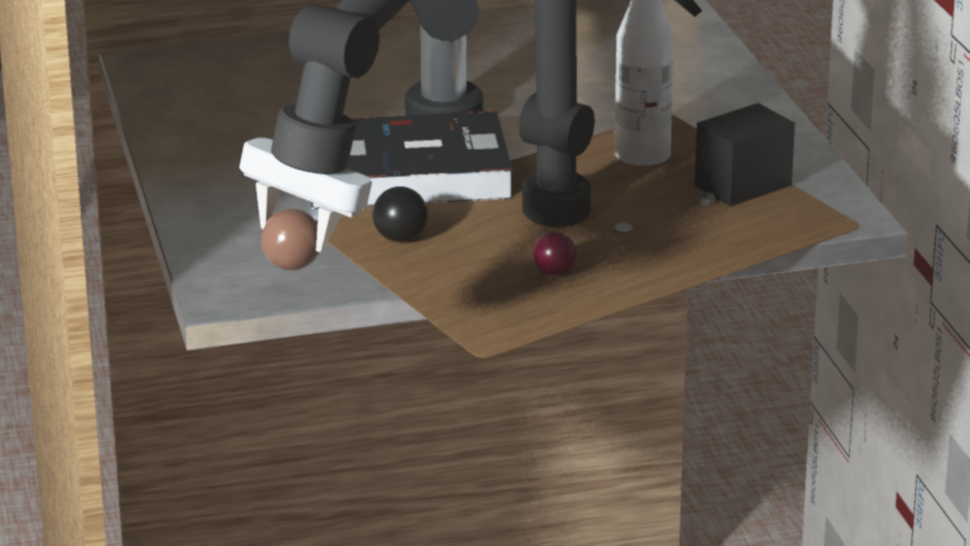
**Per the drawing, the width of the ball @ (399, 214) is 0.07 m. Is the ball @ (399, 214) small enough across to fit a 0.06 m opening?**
No.

